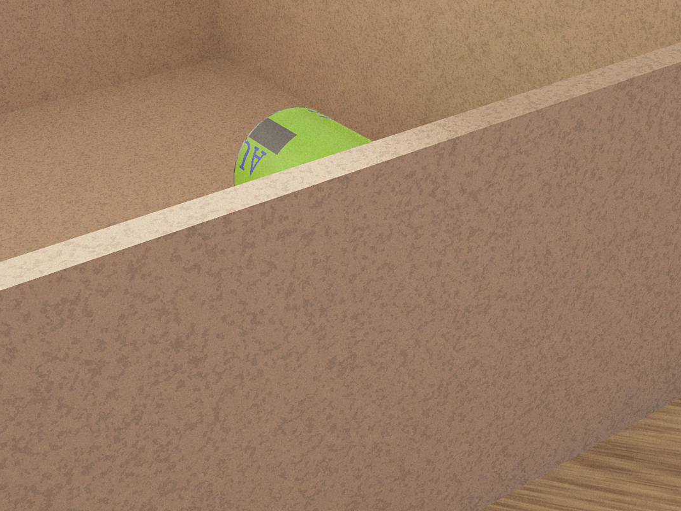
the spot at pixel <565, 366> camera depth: 27.9 cm.
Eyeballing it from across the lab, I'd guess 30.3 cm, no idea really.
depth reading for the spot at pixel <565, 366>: 27.9 cm.
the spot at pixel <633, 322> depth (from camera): 28.9 cm.
